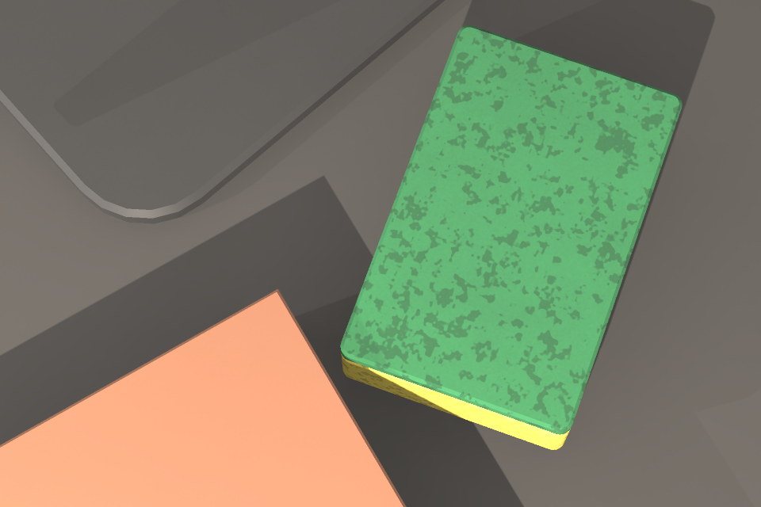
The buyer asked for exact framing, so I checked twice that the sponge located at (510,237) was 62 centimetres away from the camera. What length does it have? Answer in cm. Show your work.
Depth ≈ 62.0 cm (as stated)
Edge pixels: (447, 412), (568, 58)
Size in the image = √((568 - 447)² + (412 - 58)²) = 374 px
Focal length ≈ 2140 px
Physical size = depth × size in the image / focal length = 62.0 × 374 / 2140 = 10.8 cm
